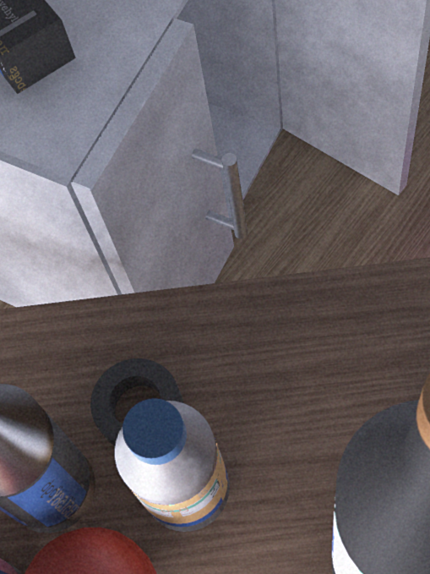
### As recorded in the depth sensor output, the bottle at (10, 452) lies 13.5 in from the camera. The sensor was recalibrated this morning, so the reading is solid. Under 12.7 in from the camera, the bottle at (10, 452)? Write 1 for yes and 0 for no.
0

